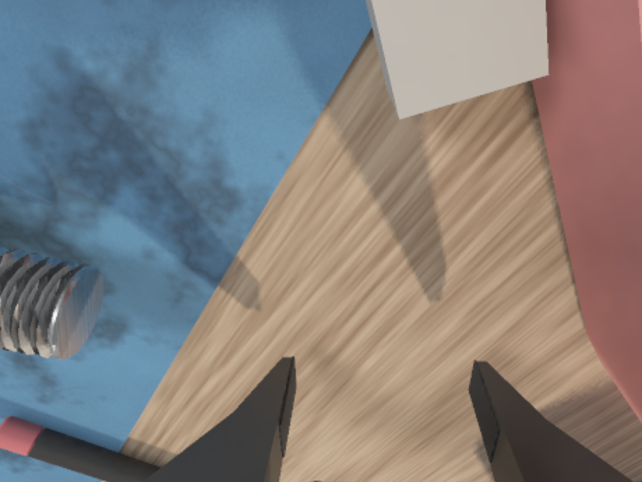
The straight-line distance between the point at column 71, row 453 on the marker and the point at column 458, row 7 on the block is 209 mm.
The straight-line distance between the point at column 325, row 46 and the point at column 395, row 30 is 32 mm.
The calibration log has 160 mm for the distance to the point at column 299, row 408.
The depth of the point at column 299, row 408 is 160 mm.
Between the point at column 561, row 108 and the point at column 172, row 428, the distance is 169 mm.
